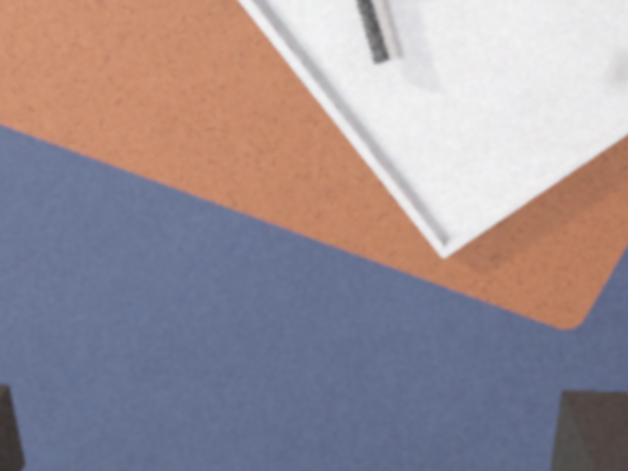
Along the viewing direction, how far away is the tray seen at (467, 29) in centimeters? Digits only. 39.3
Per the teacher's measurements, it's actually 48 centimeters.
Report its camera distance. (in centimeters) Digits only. 48
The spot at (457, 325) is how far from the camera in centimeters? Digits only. 56.3
